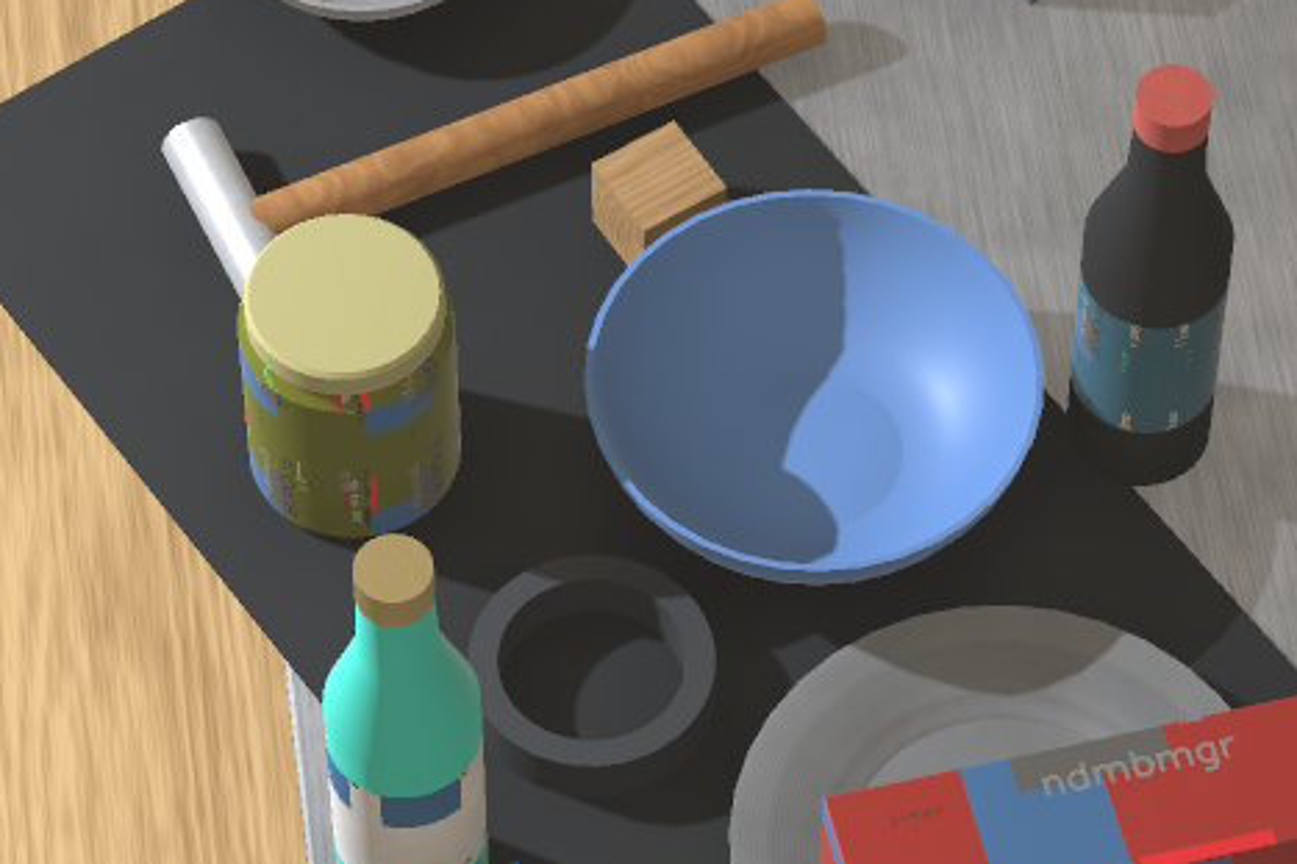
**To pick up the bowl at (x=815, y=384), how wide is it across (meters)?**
0.18m

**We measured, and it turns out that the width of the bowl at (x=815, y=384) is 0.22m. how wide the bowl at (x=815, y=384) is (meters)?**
0.22m

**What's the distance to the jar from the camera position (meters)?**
3.13m

